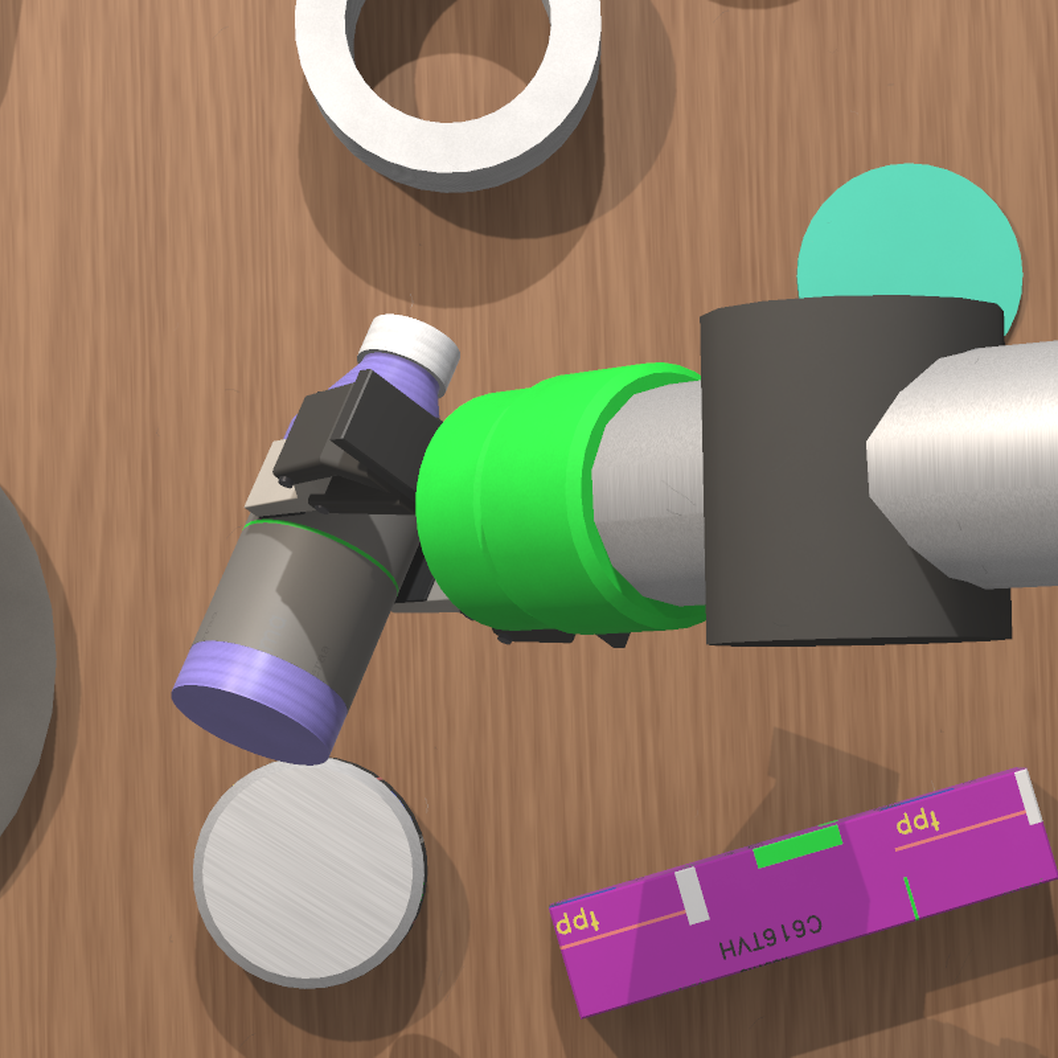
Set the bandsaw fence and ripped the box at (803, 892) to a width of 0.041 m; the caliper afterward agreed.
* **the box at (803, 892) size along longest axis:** 0.174 m
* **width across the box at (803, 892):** 0.041 m
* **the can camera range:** 1.233 m
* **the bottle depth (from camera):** 1.006 m
